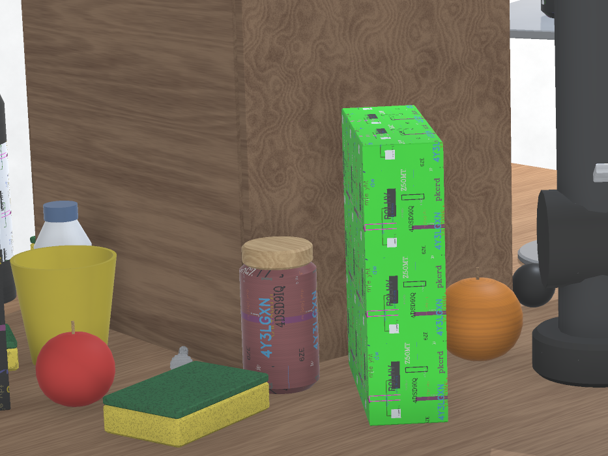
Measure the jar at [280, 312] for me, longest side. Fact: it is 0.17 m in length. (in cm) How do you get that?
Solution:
Actual size ≈ 17.0 cm (from the question)
Answer: 17.0 cm
